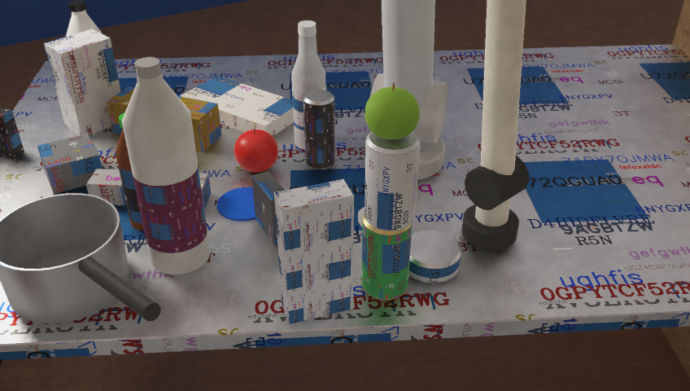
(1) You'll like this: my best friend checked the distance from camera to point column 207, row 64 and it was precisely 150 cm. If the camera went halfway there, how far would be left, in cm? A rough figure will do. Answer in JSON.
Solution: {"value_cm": 75}
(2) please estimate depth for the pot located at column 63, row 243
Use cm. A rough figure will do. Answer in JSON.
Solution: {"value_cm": 99}
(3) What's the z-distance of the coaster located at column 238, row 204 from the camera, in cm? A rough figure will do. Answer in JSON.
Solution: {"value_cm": 108}
